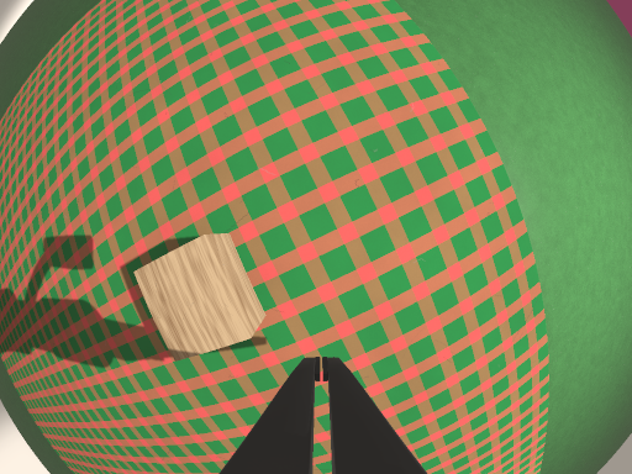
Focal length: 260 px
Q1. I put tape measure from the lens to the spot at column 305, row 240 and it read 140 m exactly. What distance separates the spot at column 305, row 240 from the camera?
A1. That 140 m doesn't fit this picture. I'd estimate 144 mm.

